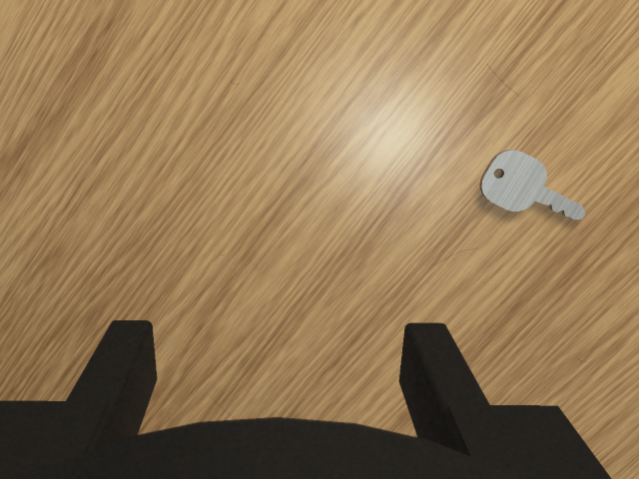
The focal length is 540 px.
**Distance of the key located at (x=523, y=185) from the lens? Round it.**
It's 22 cm away.

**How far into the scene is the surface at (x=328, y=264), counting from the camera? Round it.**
Estimated at 24 cm.

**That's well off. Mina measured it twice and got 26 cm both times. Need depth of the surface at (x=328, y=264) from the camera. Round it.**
That's 26 cm.

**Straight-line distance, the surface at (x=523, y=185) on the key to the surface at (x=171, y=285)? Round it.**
I get 17 cm.

